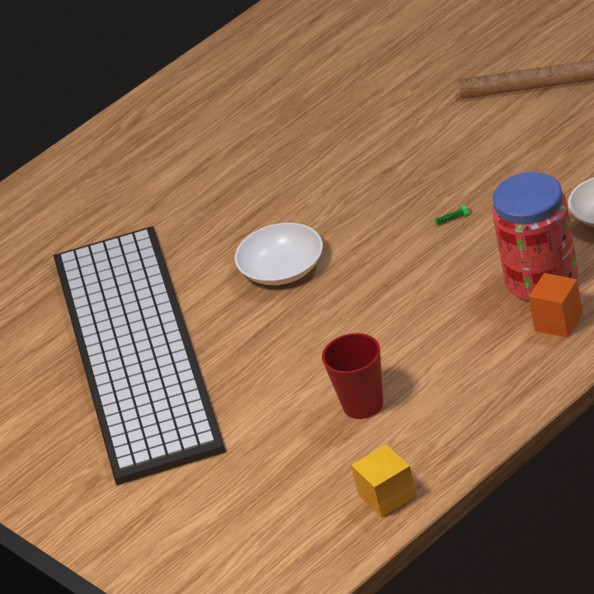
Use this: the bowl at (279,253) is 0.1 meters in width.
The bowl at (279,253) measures 0.1 meters across.
